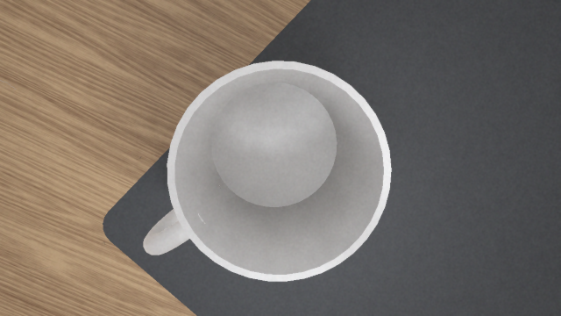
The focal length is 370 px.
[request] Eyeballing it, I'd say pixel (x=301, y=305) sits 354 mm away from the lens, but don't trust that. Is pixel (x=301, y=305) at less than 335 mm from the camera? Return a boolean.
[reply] True
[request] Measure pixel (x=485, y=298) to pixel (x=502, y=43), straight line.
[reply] 185 mm or so.
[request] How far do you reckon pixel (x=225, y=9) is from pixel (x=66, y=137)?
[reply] Straight line: 136 mm.
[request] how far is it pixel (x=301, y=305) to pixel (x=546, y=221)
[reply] That's roughly 189 mm.
